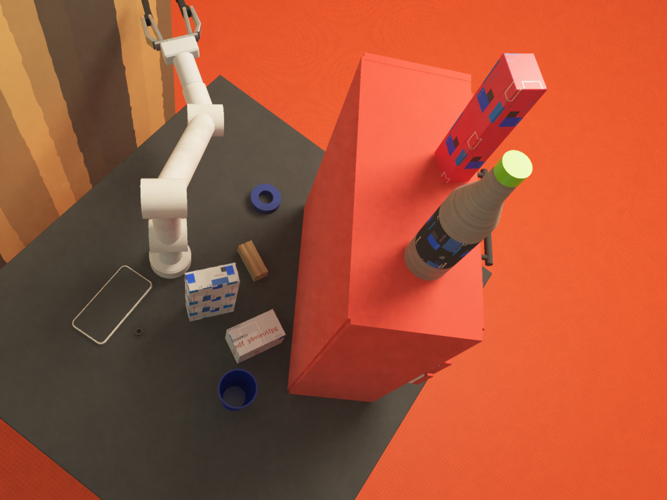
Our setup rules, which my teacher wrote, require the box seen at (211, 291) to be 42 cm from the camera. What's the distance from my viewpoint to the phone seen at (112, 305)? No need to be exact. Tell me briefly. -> Approximately 111 cm.
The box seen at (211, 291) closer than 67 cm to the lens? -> No
